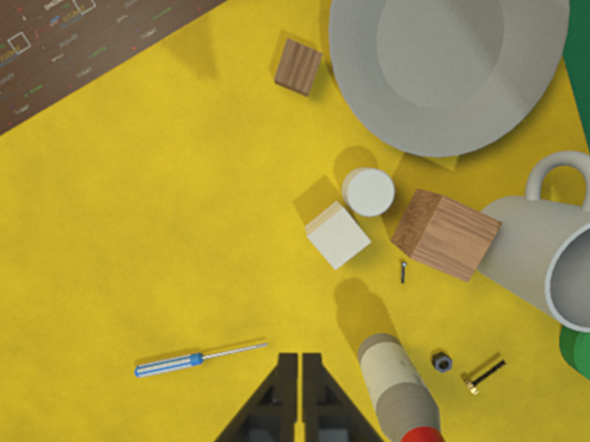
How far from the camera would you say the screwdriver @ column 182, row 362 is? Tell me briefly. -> 0.287m.
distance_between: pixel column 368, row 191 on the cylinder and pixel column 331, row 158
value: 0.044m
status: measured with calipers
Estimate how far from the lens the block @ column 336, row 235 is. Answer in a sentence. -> The depth is 0.239m.
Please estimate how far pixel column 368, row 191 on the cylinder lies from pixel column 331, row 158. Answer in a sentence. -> It comes to 0.044m.
